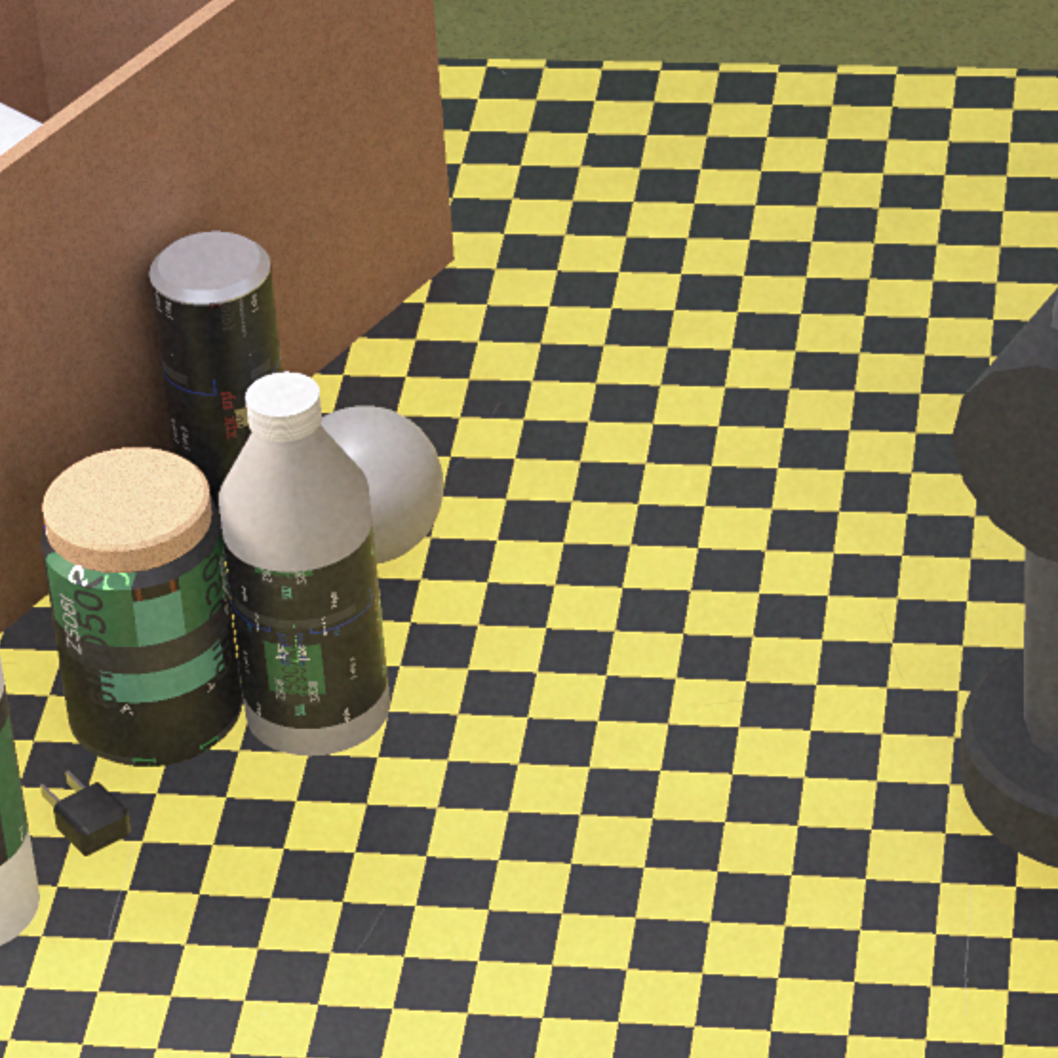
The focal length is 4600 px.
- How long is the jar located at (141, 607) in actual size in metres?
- 0.13 meters
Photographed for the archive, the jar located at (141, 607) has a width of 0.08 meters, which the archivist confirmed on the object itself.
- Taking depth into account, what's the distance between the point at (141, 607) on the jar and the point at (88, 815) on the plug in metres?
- 0.1 meters
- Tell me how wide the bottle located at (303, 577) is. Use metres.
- 0.07 meters
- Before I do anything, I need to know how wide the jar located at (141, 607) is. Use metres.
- 0.08 meters
